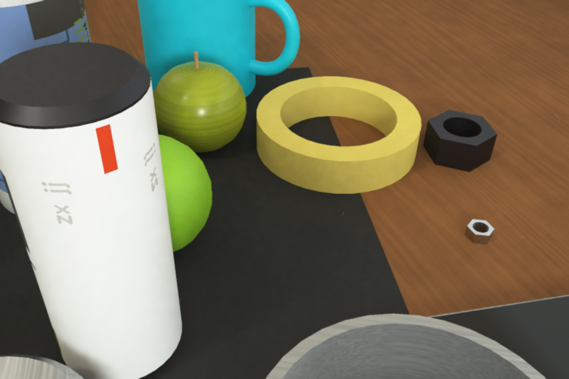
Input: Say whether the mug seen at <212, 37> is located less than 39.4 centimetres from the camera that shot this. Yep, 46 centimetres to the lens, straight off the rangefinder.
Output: No
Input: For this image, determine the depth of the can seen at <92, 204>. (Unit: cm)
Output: 21.7 centimetres
